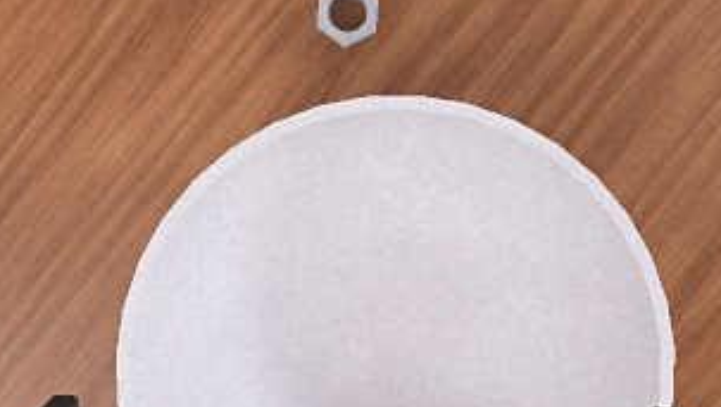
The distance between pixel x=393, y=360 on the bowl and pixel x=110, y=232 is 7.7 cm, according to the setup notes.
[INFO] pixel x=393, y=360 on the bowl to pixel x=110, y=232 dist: 7.7 cm.
